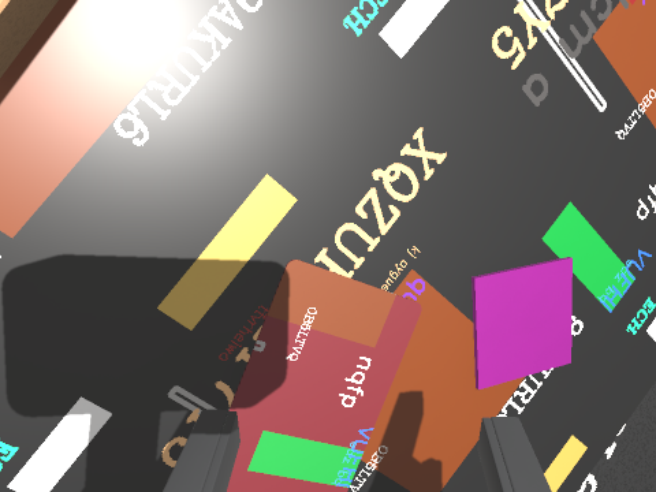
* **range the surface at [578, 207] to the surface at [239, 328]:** 0.139m
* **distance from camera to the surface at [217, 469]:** 0.112m
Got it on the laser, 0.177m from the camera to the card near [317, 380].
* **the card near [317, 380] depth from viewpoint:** 0.177m
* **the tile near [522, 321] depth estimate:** 0.199m
